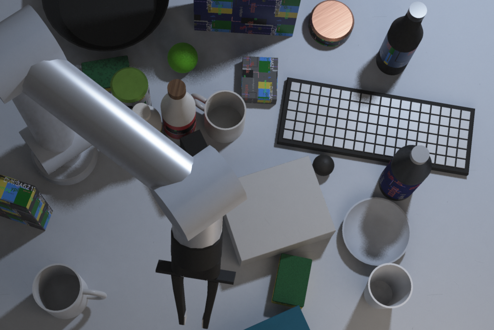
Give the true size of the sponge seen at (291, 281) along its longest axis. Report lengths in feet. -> 0.3ft
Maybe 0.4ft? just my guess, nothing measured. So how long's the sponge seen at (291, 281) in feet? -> 0.3ft
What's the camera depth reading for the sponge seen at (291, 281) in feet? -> 5.4ft
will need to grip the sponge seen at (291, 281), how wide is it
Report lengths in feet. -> 0.2ft
